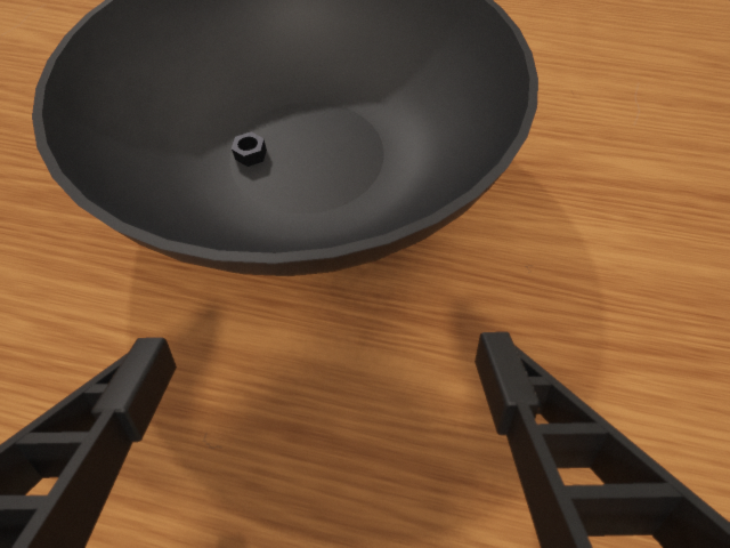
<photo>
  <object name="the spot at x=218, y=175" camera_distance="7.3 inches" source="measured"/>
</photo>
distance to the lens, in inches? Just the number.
7.3
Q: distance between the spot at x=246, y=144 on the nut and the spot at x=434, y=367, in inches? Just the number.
5.1
